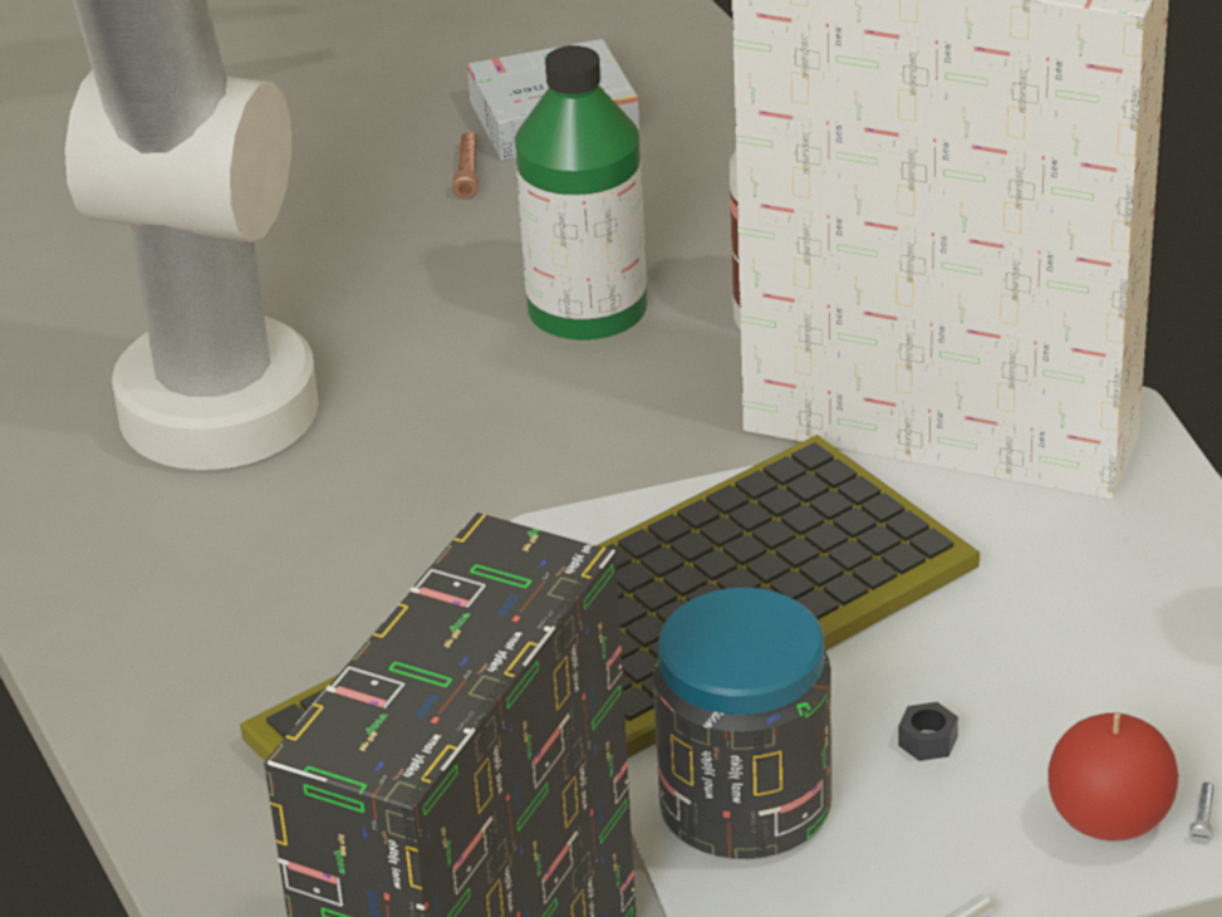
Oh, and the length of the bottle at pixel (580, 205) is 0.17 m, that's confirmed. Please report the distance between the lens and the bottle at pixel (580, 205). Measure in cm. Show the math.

Real span ≈ 17.0 cm (as stated)
Opposite edges: (572, 45), (588, 340)
Span in the image = √((588 − 572)² + (340 − 45)²) = 295 px
Focal length ≈ 3240 px
Distance from the camera = focal length × real span / span in the image = 3240 × 17.0 / 295 = 186.7 cm
